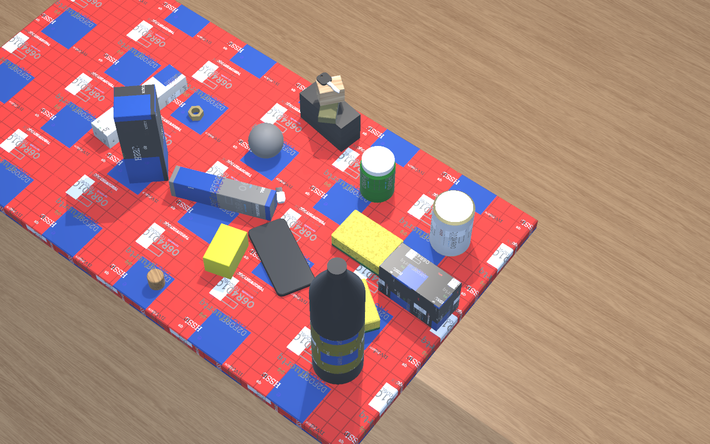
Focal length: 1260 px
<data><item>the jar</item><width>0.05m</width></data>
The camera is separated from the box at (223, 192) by 1.81m.
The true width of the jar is 0.05m.
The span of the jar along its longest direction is 0.09m.
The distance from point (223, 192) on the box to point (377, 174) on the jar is 0.22m.
